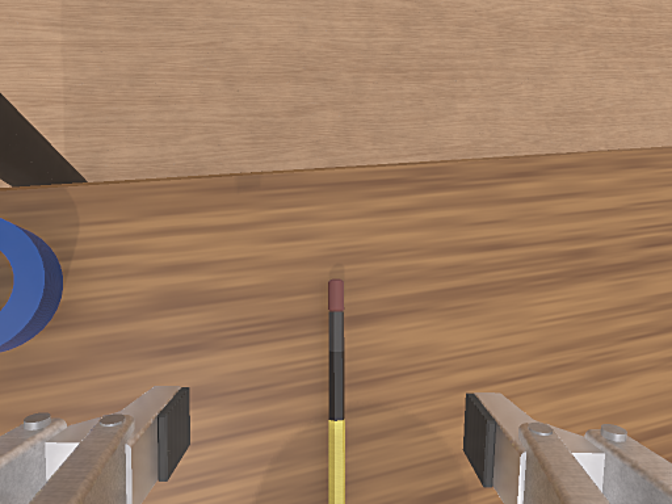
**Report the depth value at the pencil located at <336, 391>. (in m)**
Roughly 0.191 metres.

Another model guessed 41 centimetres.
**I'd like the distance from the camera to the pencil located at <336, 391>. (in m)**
Roughly 0.191 metres.

